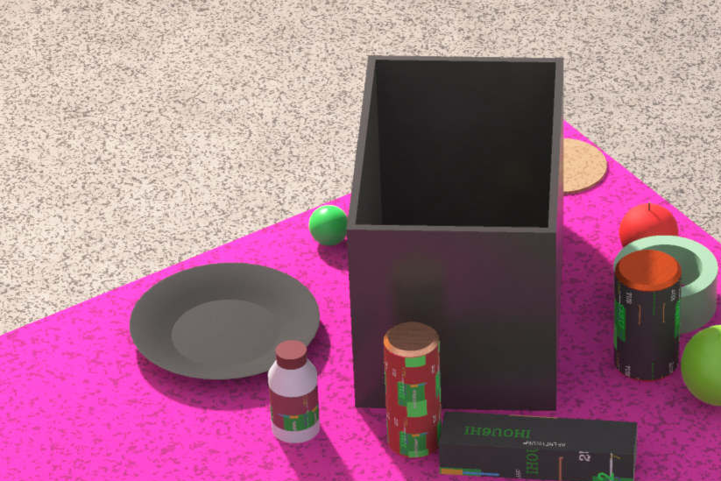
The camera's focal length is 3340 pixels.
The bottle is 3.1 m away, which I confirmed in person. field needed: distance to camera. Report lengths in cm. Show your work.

Depth = 310.0 cm, as given
There's nothing to calculate: the depth is 310.0 cm.
